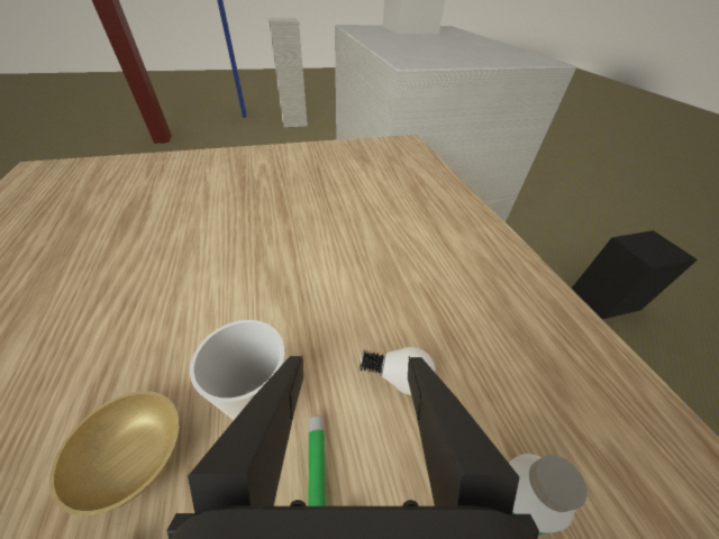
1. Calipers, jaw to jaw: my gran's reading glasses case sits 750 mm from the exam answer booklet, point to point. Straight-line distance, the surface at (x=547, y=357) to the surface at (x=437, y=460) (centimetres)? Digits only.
32.5
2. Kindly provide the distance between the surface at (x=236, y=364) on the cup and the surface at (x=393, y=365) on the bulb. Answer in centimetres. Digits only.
15.8
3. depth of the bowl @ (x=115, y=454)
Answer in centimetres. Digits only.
28.4
